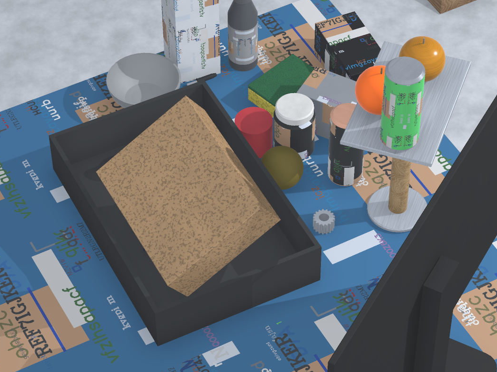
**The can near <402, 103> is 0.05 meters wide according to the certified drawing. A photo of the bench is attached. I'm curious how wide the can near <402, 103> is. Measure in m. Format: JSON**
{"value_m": 0.05}

